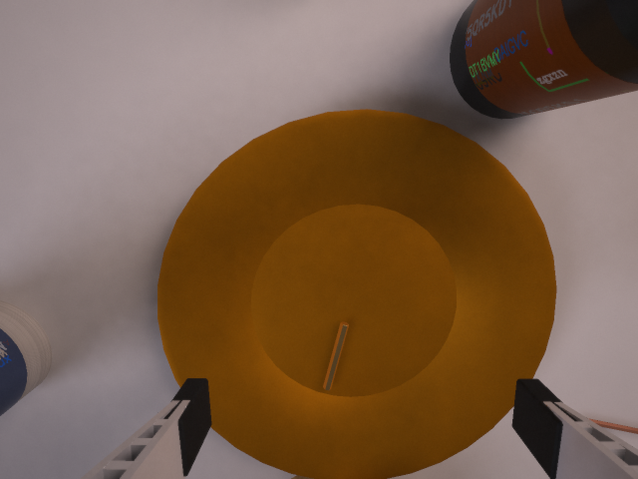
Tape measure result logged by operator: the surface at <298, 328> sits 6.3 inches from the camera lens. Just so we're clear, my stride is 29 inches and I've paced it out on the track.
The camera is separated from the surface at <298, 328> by 6.3 inches.
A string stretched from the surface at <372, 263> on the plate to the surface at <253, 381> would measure 3.1 inches.
